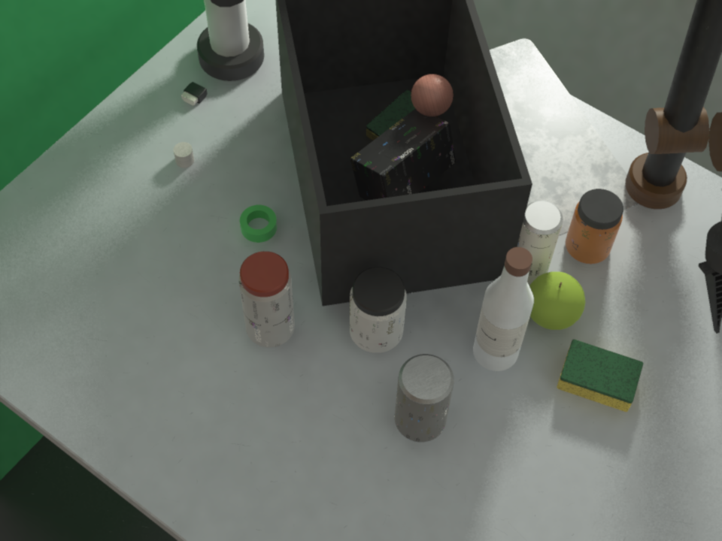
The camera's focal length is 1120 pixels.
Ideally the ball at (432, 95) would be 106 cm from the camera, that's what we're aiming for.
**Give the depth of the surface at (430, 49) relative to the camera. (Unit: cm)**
167cm

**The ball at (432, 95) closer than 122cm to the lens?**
no

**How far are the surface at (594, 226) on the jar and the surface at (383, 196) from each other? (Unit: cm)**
28cm

